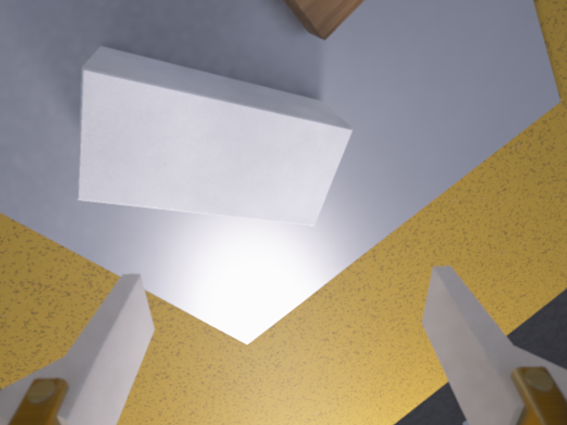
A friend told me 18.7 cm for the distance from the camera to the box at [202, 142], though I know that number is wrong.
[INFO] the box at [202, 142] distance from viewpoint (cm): 16.1
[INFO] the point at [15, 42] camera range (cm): 16.2
